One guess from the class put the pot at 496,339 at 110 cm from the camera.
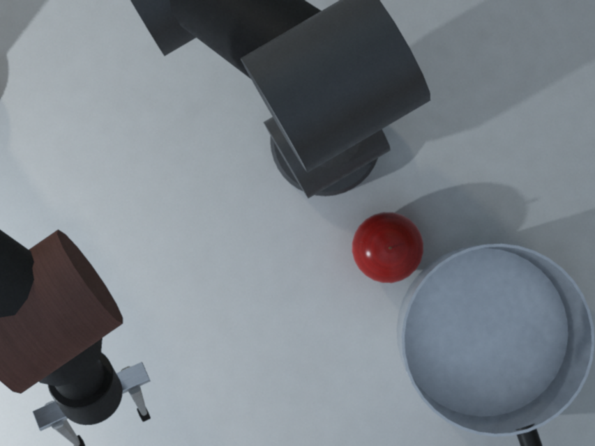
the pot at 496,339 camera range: 157 cm.
